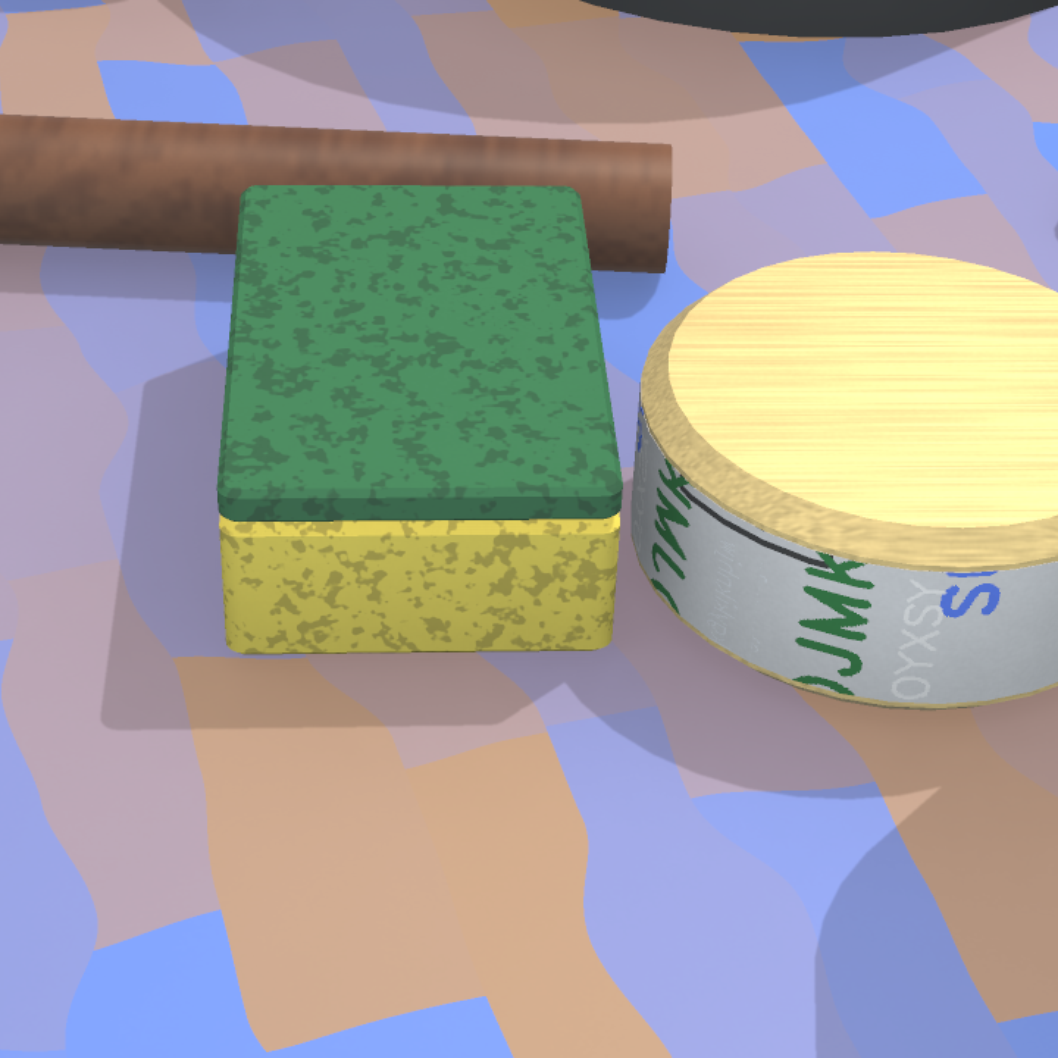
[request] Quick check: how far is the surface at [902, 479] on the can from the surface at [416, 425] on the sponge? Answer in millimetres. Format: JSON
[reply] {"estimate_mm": 73}
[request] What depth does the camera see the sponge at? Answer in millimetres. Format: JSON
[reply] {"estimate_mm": 358}
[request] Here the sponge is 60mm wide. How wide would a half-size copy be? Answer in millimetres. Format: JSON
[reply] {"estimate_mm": 30}
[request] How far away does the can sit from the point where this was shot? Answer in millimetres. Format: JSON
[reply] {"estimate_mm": 350}
